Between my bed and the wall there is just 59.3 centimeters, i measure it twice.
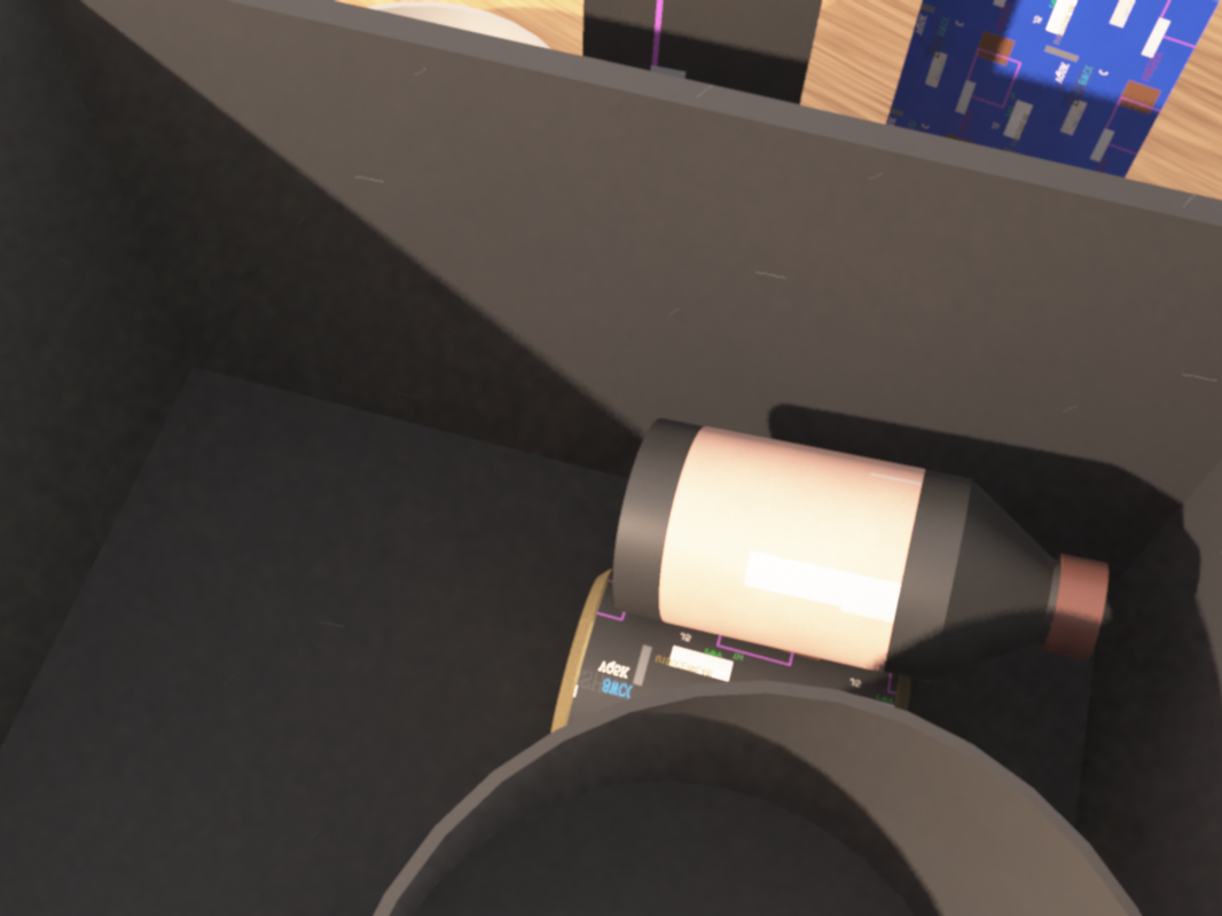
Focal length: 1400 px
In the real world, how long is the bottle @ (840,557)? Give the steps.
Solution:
Distance from the camera: about 41.3 cm
Edge pixels: (622, 513), (1101, 612)
Size in pixels = sqrt((1101 - 622)^2 + (612 - 513)^2) = 489 px
Physical size = distance from the camera * size in pixels / focal length = 41.3 * 489 / 1400 = 14.4 cm
